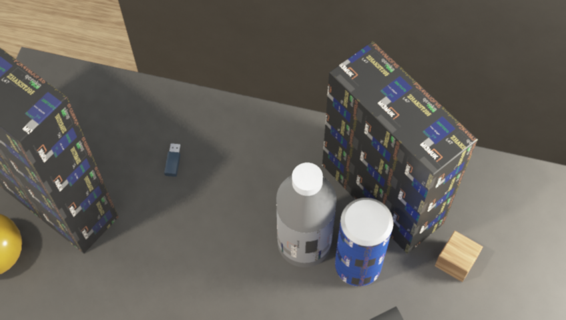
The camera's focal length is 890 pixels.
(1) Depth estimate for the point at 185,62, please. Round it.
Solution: 65 inches.
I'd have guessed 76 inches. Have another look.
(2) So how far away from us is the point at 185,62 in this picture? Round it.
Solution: 65 inches.
